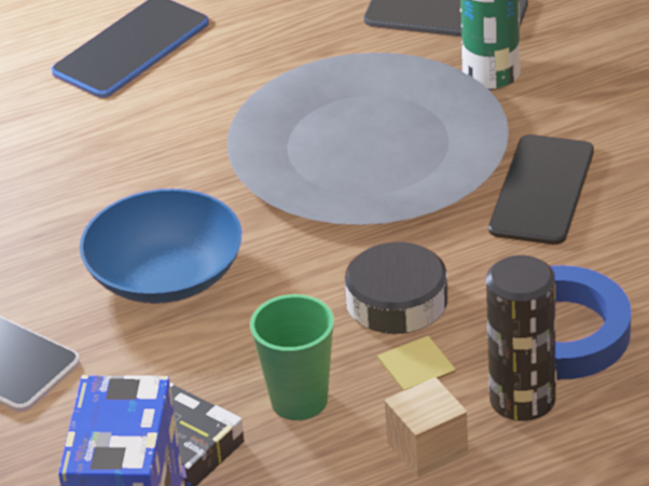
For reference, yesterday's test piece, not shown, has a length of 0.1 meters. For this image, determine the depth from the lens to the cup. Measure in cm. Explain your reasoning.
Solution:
Physical size ≈ 9.8 cm
Opposite edges: (284, 295), (316, 415)
Size in pixels = √((316 − 284)² + (415 − 295)²) = 124 px
Focal length ≈ 2500 px
Distance = focal length × physical size / size in pixels = 2500 × 9.8 / 124 = 197.6 cm
